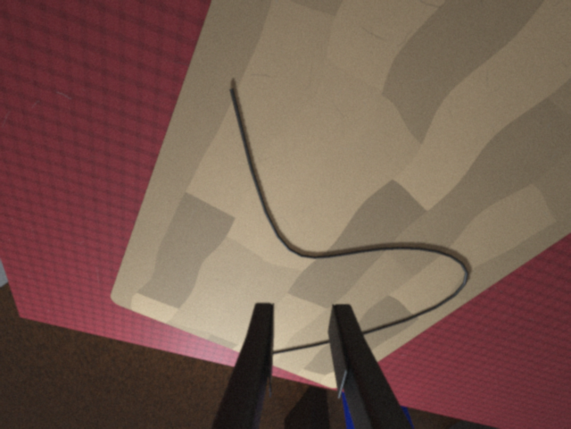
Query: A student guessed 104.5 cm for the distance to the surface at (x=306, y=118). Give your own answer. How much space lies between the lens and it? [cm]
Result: 18.2
